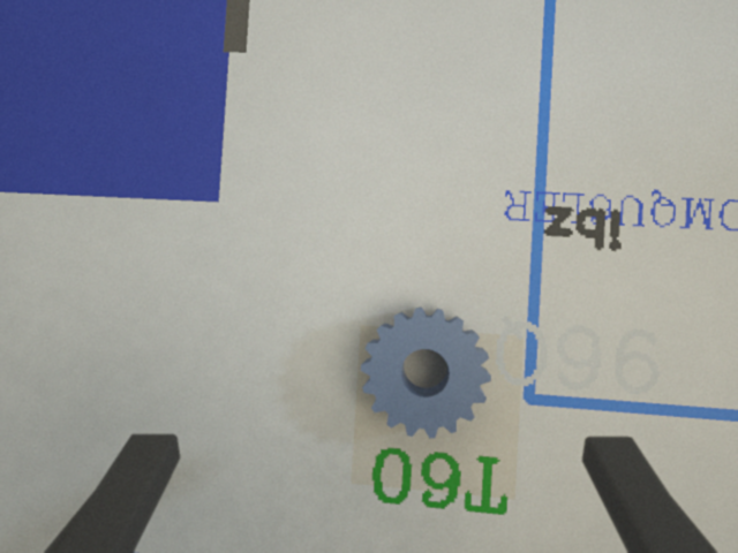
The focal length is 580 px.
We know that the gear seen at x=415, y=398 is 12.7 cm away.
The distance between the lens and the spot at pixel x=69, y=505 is 14.9 cm.
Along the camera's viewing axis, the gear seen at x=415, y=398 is 12.7 cm out.
